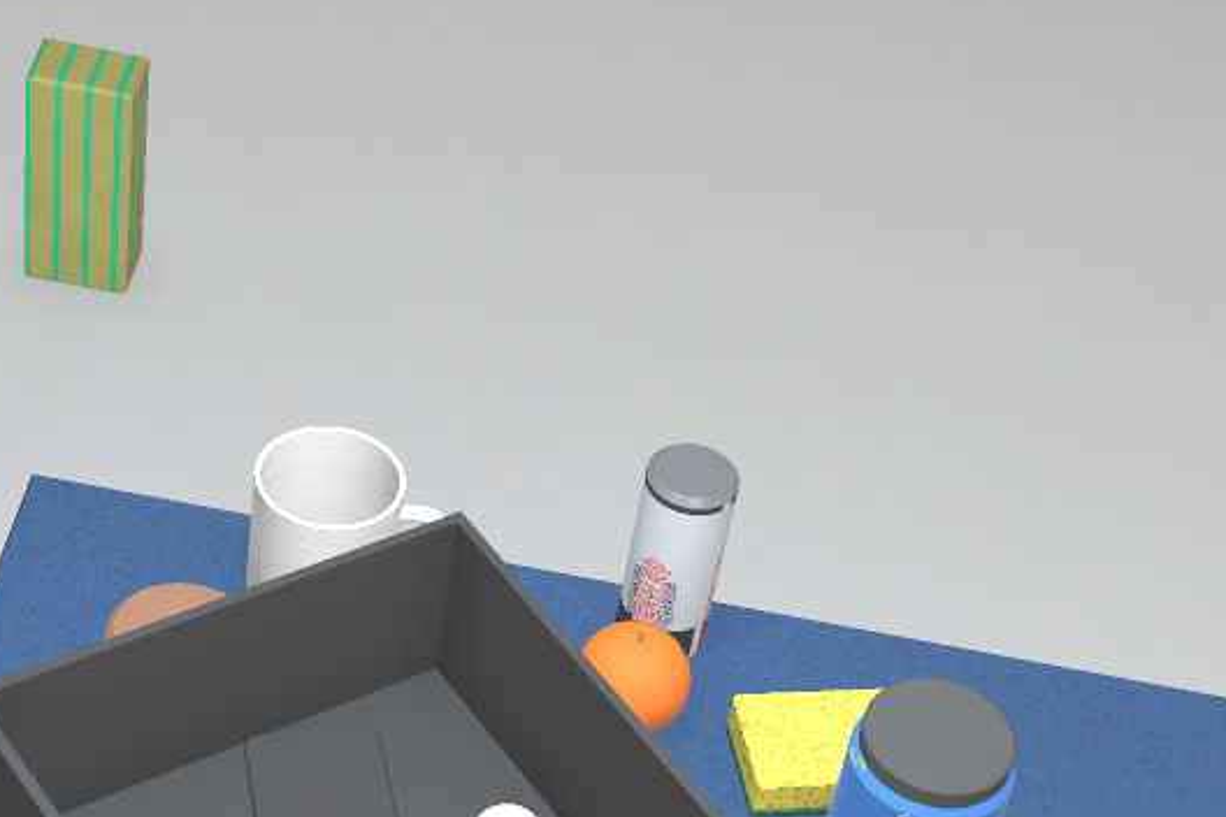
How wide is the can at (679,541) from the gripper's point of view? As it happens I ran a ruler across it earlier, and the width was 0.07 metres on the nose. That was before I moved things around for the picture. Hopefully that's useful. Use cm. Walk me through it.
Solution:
Real size ≈ 7.0 cm (as stated)
No estimate is needed, so the answer is 7.0 cm.
